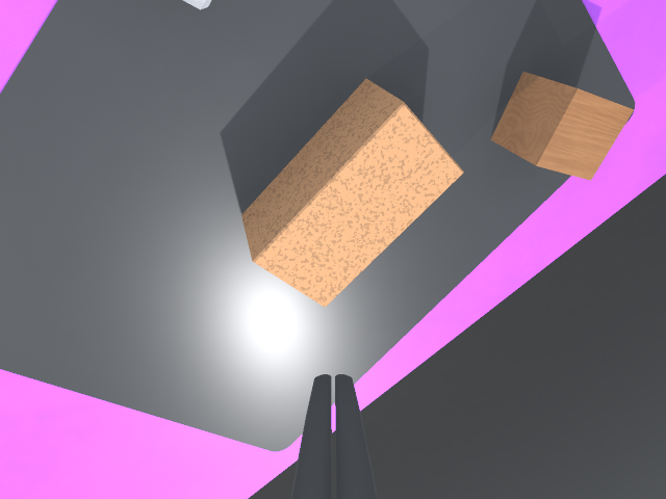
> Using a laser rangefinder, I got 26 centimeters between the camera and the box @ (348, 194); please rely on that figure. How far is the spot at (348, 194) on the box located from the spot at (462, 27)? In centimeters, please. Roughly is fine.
14 centimeters
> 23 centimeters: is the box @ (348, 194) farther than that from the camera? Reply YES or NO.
YES
